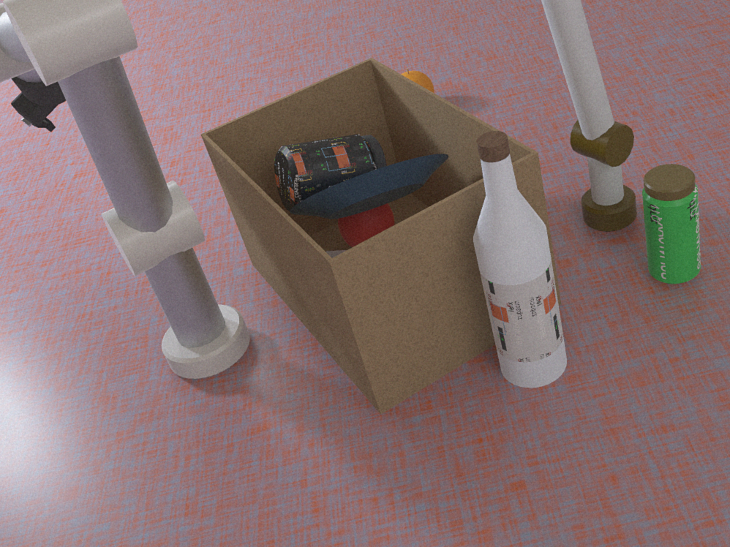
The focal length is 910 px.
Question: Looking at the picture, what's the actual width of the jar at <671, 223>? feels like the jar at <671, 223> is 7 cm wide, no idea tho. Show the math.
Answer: Distance from the camera: about 105.6 cm
Edges: (645, 225), (698, 221)
Size in pixels = sqrt((698 - 645)^2 + (225 - 221)^2) = 53 px
Actual size = distance from the camera * size in pixels / focal length = 105.6 * 53 / 910 = 6.2 cm
